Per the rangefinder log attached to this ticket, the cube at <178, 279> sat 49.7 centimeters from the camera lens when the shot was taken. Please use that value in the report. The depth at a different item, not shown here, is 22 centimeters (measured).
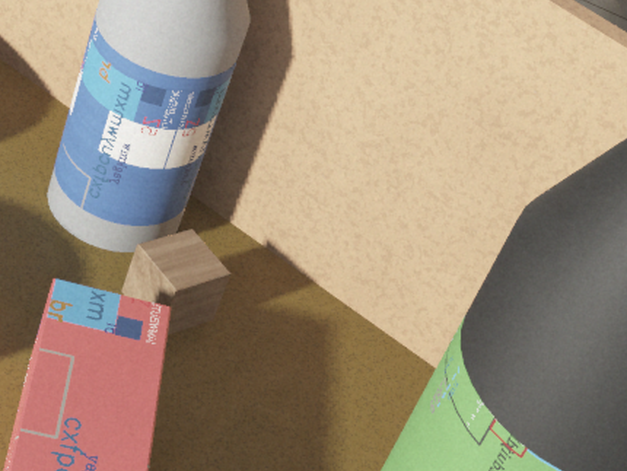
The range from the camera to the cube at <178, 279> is 49.7 centimeters.
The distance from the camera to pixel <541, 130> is 47.4 centimeters.
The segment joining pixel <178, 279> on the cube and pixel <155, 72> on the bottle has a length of 7.2 centimeters.
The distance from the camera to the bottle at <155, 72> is 48.2 centimeters.
